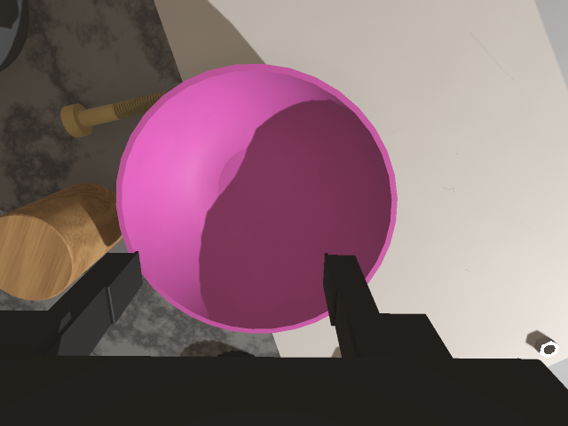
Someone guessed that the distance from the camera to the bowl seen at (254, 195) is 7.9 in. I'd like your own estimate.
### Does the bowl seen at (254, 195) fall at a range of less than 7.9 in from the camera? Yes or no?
no

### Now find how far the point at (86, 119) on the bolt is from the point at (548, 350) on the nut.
Just about 14.3 in.

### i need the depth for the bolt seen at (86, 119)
It's 8.7 in away.

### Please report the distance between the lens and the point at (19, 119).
Depth: 9.2 in.

